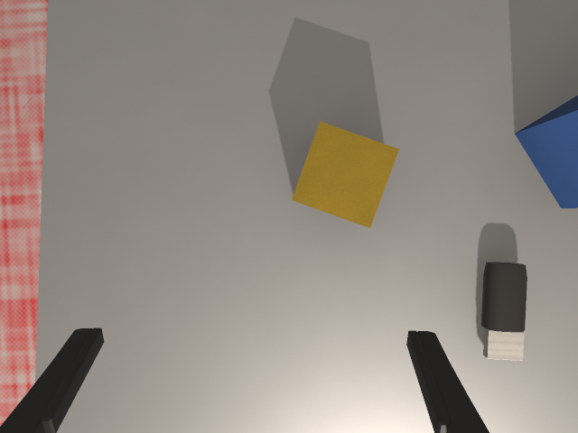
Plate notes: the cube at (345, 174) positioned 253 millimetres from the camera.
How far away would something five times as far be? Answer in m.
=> 1.265
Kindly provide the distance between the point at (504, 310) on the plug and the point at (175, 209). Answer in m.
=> 0.202
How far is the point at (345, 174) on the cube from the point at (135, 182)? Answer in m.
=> 0.134
